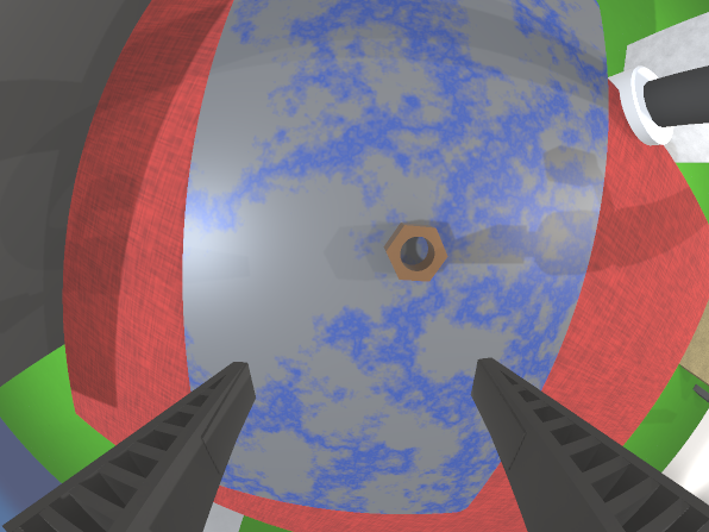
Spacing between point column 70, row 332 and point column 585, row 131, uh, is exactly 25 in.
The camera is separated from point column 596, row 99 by 7.3 in.
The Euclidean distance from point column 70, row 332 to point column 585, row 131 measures 25 in.
